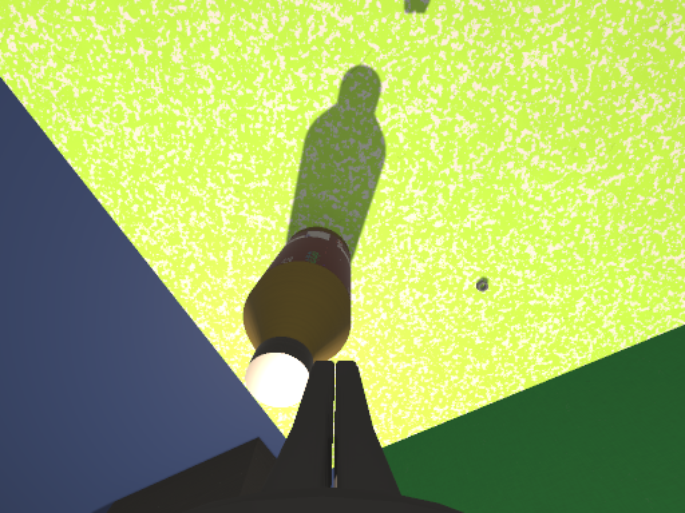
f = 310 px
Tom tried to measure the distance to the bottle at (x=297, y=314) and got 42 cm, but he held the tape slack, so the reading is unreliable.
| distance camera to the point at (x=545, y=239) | 30 cm |
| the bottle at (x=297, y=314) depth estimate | 16 cm |
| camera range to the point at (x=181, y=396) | 132 cm |
